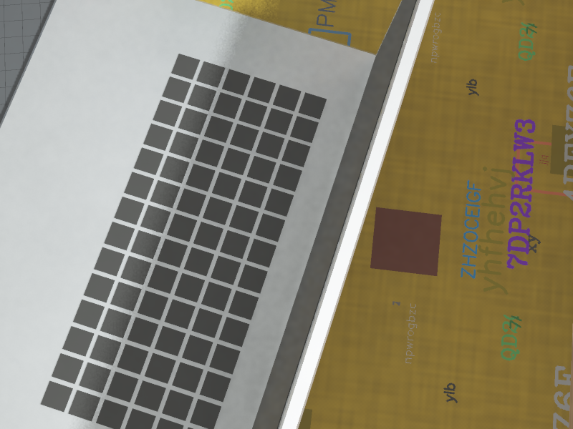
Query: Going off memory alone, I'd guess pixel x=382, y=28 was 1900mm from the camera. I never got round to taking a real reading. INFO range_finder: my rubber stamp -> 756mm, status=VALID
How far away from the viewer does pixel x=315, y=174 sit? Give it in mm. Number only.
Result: 749
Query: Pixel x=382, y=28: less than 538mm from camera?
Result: No.
